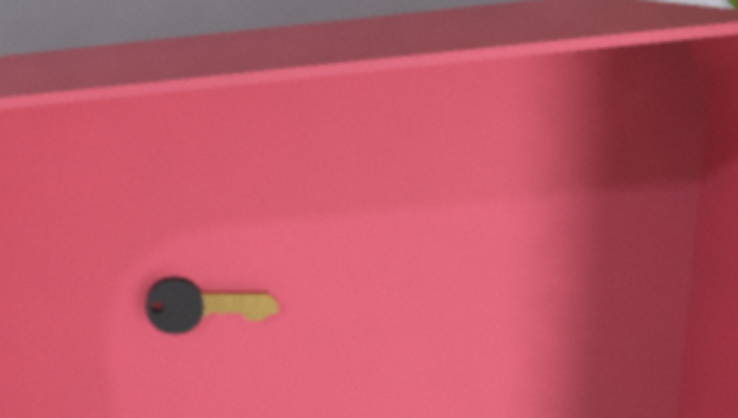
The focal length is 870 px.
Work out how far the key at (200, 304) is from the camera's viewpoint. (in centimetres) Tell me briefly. That's 26.3cm.
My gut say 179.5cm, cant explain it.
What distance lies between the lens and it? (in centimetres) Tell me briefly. Estimated at 26.3cm.
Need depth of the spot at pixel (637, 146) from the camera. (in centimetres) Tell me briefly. 28cm.
